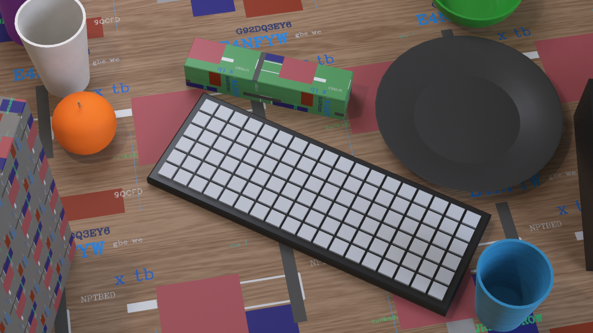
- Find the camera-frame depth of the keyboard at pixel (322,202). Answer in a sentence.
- In camera coordinates, the keyboard at pixel (322,202) has a depth of 1.216 m.
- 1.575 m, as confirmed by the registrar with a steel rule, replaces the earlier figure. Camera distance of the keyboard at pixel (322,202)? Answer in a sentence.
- The keyboard at pixel (322,202) sits 1.575 m from the camera.
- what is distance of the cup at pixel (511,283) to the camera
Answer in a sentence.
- The cup at pixel (511,283) sits 1.52 m from the camera.
